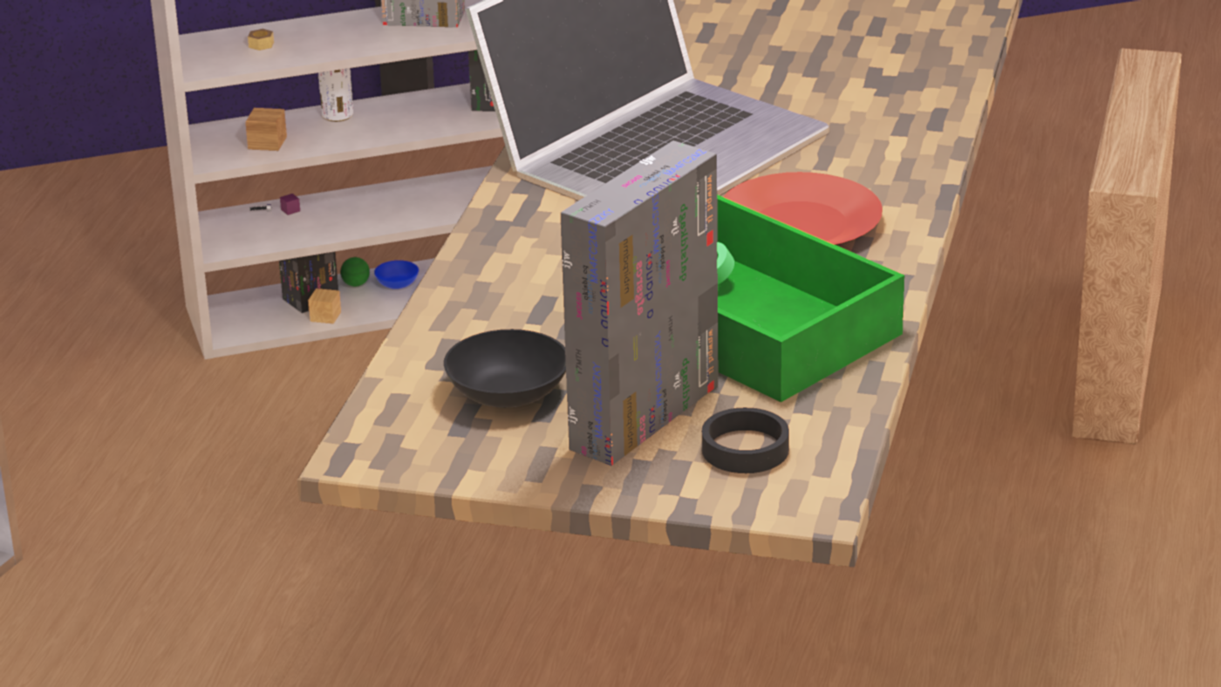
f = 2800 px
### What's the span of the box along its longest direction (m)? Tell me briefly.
It comes to about 0.3 m.

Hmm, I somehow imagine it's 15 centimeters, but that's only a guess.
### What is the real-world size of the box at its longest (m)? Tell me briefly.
close to 0.3 m

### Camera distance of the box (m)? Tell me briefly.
That's 2.85 m.

